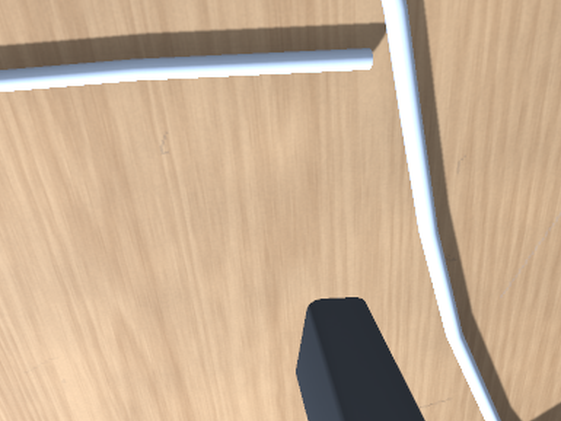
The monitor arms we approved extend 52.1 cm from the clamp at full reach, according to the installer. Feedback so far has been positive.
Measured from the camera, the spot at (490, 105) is 15.5 cm away.
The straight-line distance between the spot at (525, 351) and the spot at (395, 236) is 6.7 cm.
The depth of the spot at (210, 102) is 13.8 cm.
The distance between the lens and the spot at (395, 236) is 17.3 cm.
